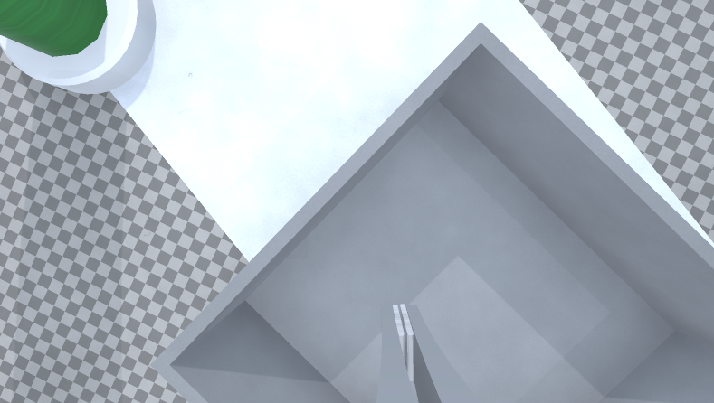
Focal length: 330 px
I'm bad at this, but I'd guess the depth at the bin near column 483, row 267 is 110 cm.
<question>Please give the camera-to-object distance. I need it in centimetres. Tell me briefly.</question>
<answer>It's roughly 20.6 cm from the lens.</answer>
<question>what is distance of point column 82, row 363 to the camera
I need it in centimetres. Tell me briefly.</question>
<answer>About 22.4 cm.</answer>
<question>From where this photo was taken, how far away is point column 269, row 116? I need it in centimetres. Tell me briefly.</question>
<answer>Maybe 21.3 cm.</answer>
